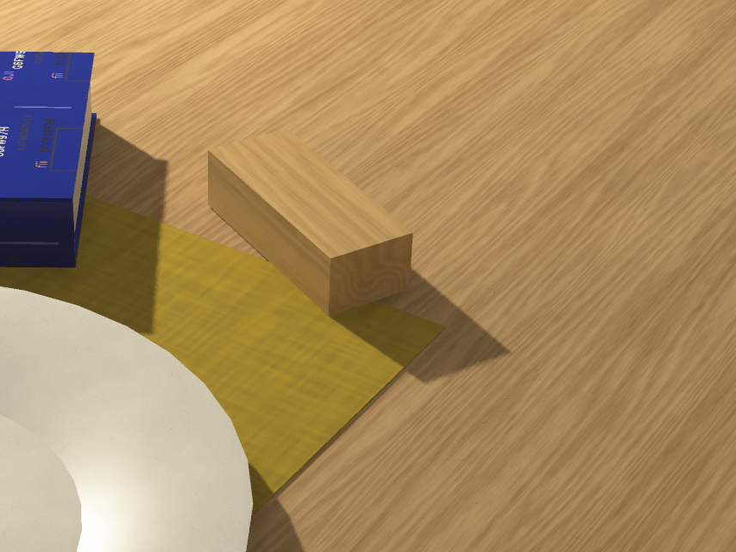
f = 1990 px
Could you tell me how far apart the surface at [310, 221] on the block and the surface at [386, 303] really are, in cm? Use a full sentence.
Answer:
The segment joining the surface at [310, 221] on the block and the surface at [386, 303] has a length of 4.1 centimeters.
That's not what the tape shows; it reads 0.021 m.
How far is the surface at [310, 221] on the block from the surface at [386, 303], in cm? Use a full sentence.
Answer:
The Euclidean distance from the surface at [310, 221] on the block to the surface at [386, 303] measures 2.1 centimeters.
